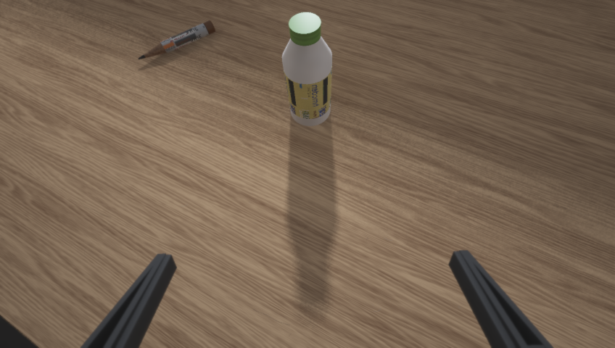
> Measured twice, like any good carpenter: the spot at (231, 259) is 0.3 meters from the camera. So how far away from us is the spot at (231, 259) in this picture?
The depth is 0.3 meters.
